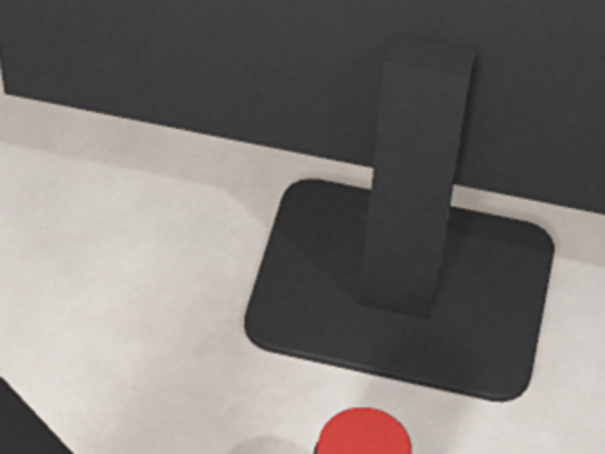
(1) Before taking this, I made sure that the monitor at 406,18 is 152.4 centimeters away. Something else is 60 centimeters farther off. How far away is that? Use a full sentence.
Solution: Going by the figure you gave, it's 212.4 centimeters.
